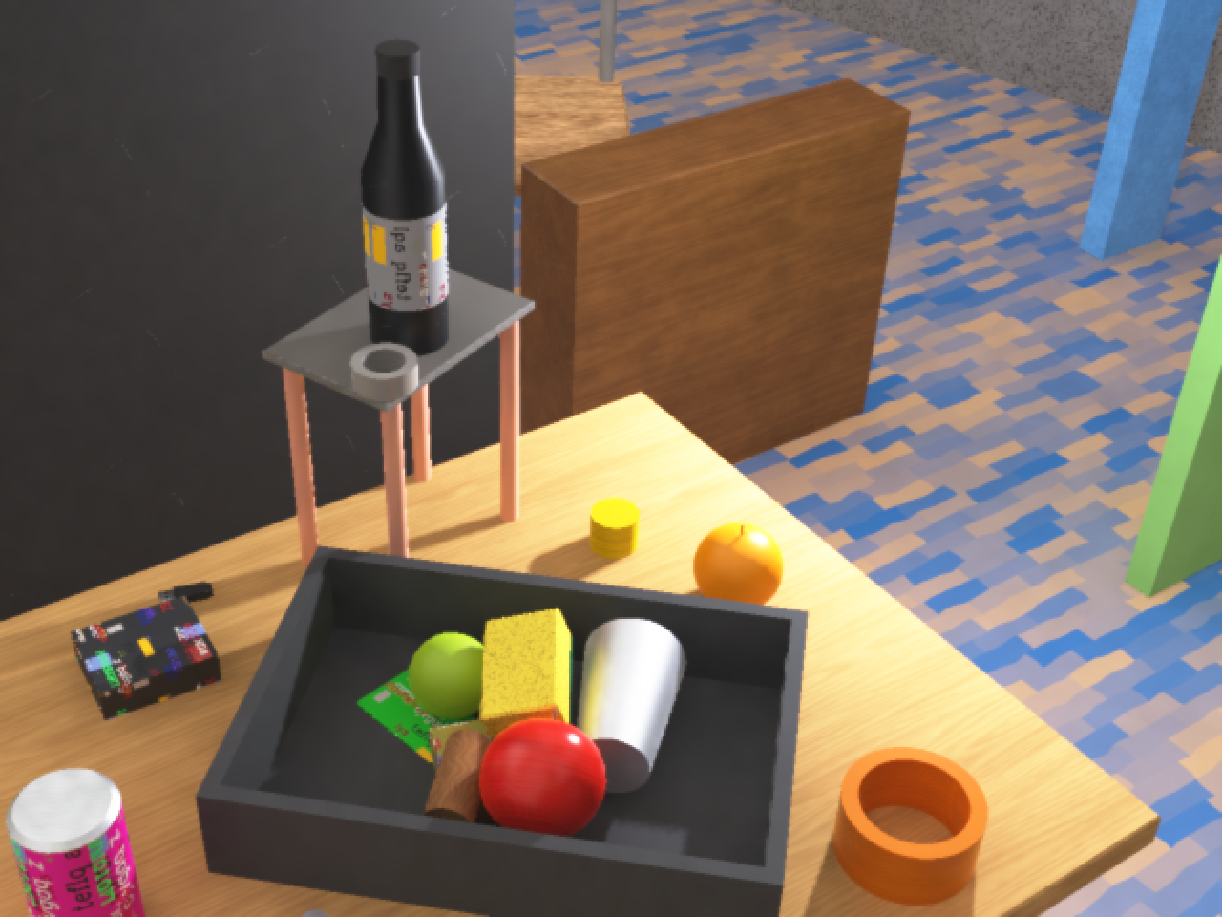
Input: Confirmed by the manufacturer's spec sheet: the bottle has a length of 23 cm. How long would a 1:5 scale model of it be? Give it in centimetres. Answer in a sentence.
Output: It works out to 4.6 cm.
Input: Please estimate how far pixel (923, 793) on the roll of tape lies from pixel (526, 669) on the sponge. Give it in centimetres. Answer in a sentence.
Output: A string stretched from pixel (923, 793) on the roll of tape to pixel (526, 669) on the sponge would measure 29.7 cm.
